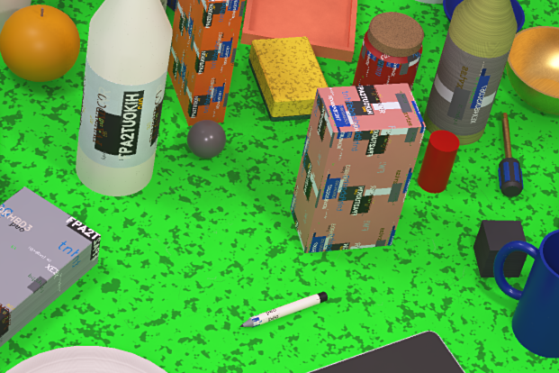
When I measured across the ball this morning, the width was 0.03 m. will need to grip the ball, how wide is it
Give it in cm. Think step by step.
Physical span = 3.0 cm (as stated)
So the width is 3.0 cm.
